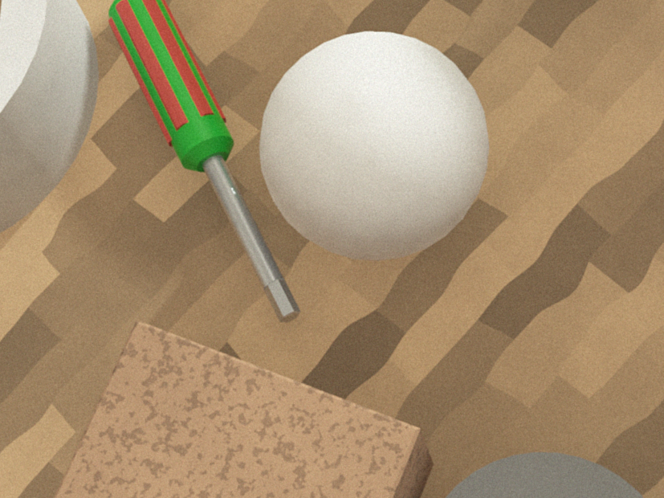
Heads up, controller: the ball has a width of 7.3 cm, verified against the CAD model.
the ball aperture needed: 7.3 cm.
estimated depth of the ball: 47.5 cm.
